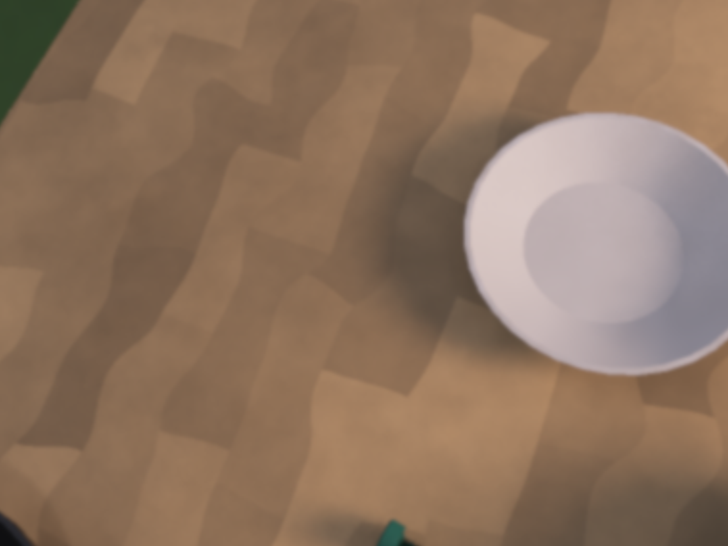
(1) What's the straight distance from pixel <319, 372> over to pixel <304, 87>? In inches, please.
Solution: About 7.3 inches.
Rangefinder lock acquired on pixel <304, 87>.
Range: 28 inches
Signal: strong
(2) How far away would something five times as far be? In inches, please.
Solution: 140 inches.
